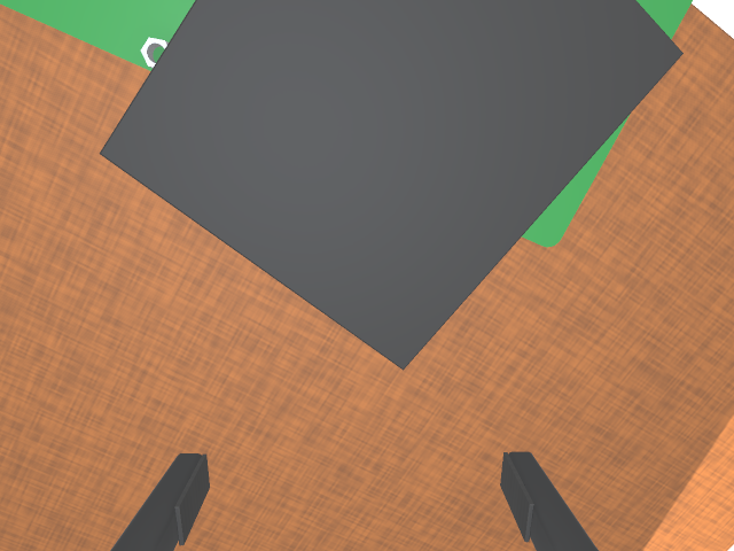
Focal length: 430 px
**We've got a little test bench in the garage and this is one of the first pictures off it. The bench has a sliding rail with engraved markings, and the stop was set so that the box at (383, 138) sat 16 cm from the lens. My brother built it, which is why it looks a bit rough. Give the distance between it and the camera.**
16 cm

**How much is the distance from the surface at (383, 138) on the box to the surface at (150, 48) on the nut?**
13.8 cm

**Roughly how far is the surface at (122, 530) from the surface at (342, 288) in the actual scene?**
26.1 cm

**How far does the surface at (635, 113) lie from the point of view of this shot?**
23.8 cm

